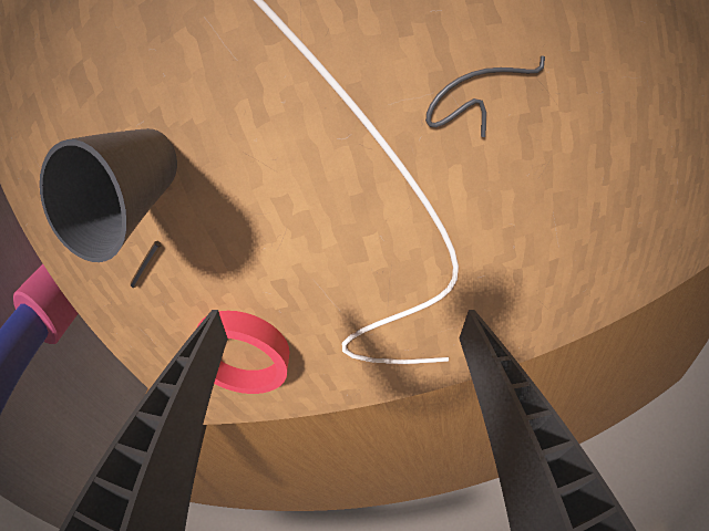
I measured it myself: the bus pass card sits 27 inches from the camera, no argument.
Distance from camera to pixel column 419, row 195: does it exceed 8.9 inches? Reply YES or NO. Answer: NO.
